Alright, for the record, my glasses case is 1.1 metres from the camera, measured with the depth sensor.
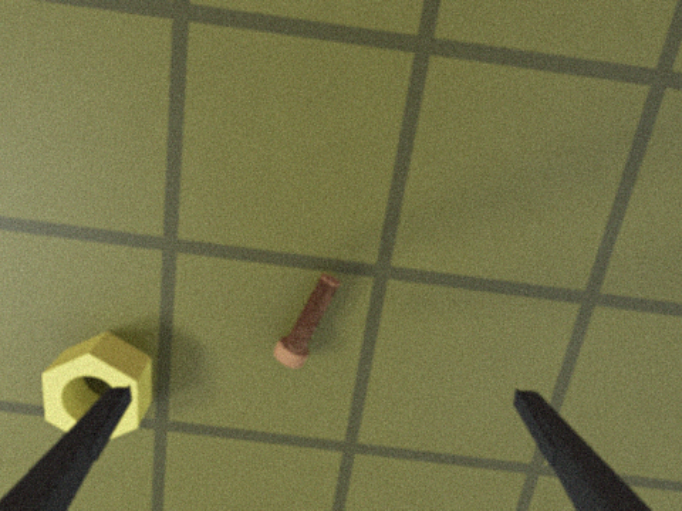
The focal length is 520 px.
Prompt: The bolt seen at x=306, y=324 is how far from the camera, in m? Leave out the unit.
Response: 0.144

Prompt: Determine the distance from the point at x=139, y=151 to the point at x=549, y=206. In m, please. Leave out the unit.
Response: 0.109

